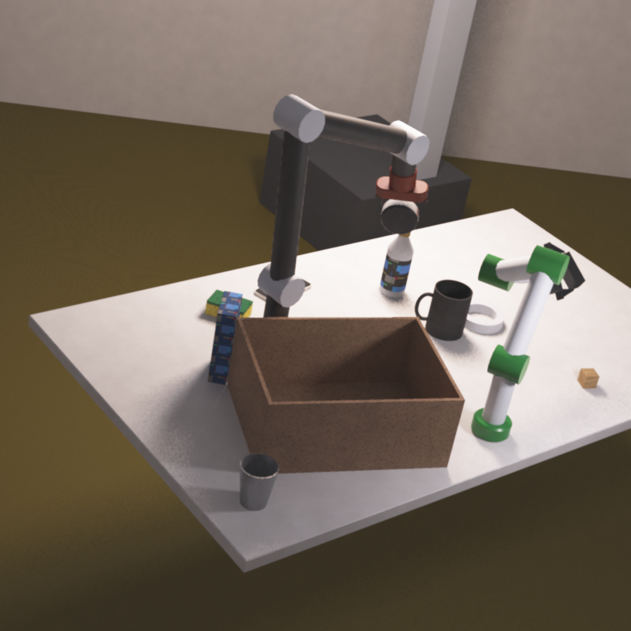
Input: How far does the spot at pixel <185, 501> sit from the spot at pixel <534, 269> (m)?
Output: Around 0.85 metres
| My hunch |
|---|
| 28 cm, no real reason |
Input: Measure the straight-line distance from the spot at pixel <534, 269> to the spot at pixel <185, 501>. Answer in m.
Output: Around 0.85 metres
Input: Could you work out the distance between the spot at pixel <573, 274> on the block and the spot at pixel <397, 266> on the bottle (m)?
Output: Around 0.43 metres
